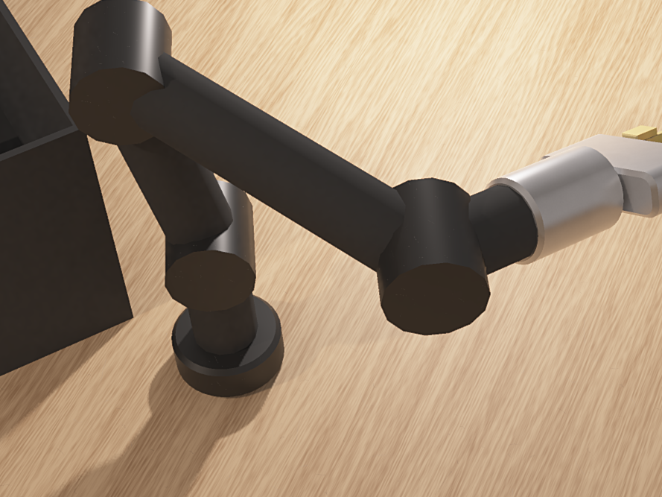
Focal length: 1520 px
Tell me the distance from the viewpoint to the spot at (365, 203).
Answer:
Approximately 96.3 cm.
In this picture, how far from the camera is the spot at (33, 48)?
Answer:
Approximately 120.4 cm.
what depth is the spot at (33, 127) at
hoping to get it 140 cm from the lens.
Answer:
Approximately 133.4 cm.
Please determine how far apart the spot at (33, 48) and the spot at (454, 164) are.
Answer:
Approximately 40.6 cm.
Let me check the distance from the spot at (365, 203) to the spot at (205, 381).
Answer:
Approximately 31.2 cm.
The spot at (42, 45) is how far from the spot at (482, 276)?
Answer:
Approximately 76.4 cm.
